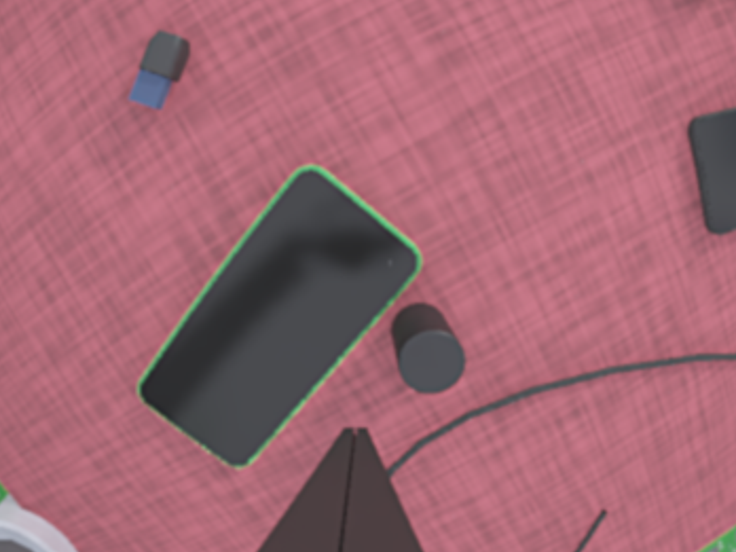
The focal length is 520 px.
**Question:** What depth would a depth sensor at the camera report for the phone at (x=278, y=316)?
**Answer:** 25.2 cm

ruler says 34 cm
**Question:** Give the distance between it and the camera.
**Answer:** 34 cm

